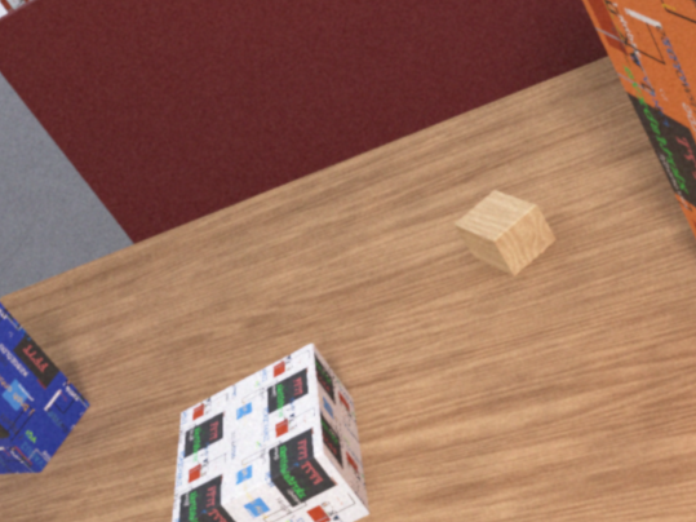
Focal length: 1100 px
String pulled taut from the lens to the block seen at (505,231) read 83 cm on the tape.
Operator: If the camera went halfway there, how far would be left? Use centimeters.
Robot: 41.5 cm
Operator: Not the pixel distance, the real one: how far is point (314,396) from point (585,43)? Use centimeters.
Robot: 78.3 cm
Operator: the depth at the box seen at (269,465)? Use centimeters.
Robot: 71 cm
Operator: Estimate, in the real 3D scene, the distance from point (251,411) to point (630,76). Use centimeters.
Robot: 34.5 cm
